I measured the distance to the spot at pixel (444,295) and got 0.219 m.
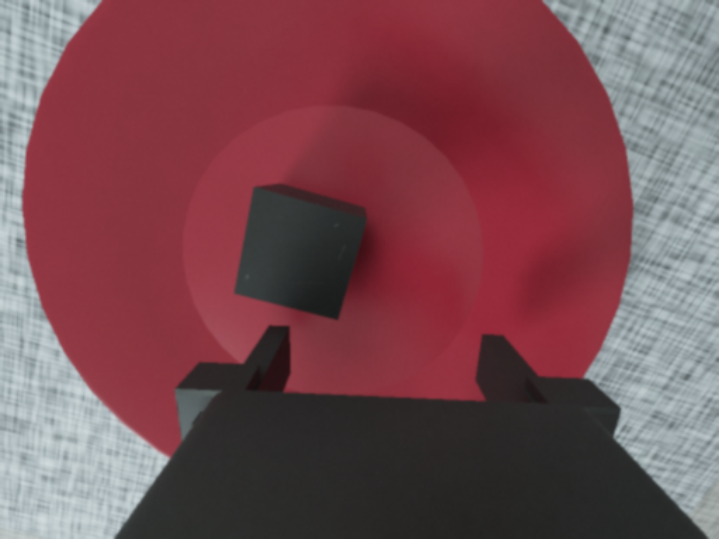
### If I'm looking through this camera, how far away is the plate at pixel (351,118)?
Approximately 0.189 m

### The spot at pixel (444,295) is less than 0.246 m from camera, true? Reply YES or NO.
YES

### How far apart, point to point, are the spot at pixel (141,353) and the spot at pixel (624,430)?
Approximately 0.357 m

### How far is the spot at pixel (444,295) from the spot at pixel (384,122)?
Approximately 0.114 m

